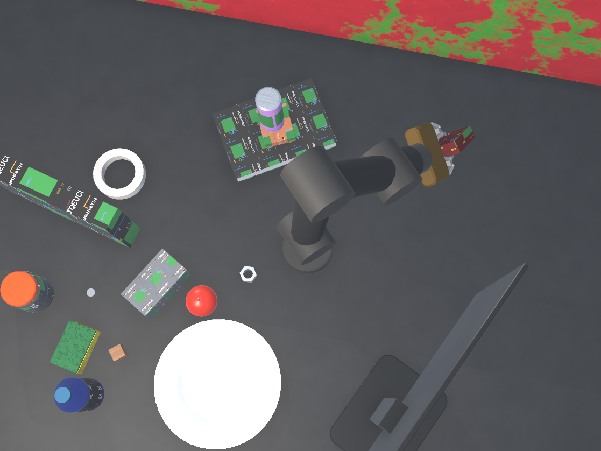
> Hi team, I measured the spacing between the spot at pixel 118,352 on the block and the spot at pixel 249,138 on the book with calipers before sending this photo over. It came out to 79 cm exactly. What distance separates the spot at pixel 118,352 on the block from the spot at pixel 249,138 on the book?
79 cm.
